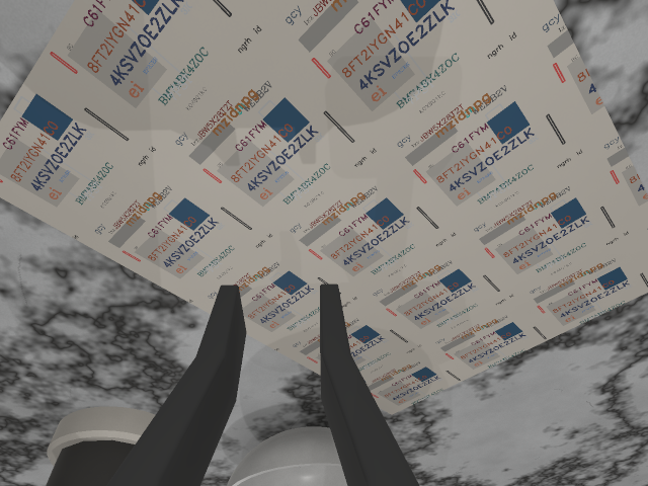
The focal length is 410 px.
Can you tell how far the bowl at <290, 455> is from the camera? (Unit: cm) 27.5
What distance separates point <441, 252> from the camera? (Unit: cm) 21.3
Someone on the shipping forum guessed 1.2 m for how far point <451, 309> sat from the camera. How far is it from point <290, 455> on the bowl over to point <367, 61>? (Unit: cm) 24.6
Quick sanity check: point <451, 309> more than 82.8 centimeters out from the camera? no
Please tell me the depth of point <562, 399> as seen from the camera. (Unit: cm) 31.9
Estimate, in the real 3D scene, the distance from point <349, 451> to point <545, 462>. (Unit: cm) 40.4
